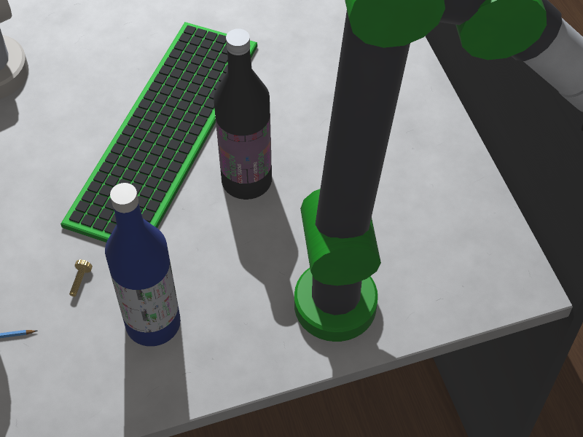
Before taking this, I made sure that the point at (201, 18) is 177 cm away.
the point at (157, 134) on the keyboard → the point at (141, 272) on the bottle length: 40 cm
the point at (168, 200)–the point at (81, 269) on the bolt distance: 17 cm
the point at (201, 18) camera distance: 177 cm
